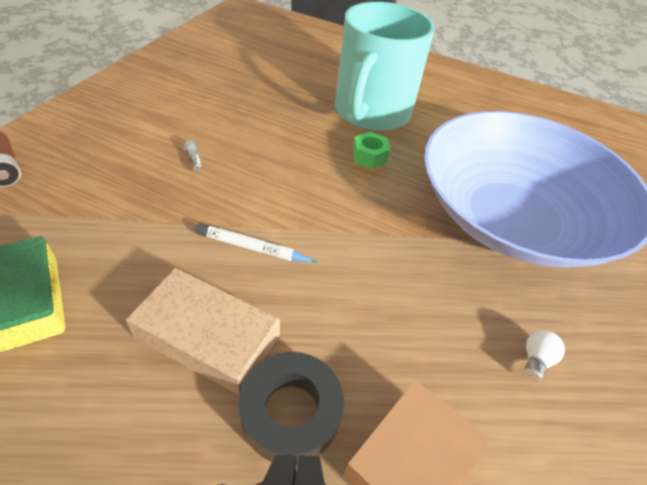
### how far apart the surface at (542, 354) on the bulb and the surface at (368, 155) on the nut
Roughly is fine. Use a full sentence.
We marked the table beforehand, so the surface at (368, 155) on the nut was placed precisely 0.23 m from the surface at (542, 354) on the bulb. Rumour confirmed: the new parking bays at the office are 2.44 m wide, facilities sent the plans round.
The Euclidean distance from the surface at (542, 354) on the bulb to the surface at (368, 155) on the nut measures 0.23 m.

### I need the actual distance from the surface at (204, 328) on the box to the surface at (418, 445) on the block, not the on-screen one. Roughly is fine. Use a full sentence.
The Euclidean distance from the surface at (204, 328) on the box to the surface at (418, 445) on the block measures 0.14 m.

